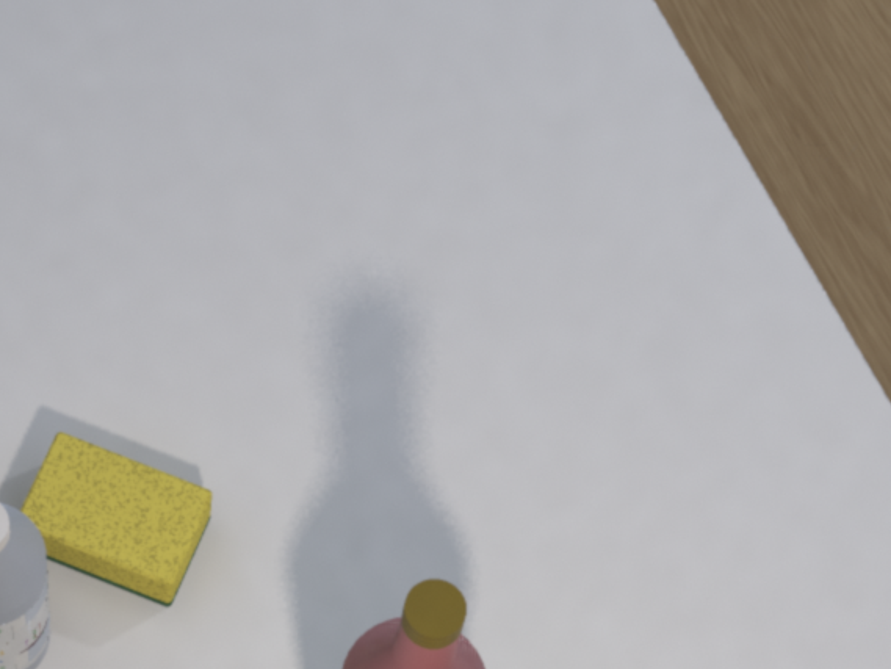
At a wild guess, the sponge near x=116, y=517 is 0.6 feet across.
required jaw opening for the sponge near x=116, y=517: 0.2 feet
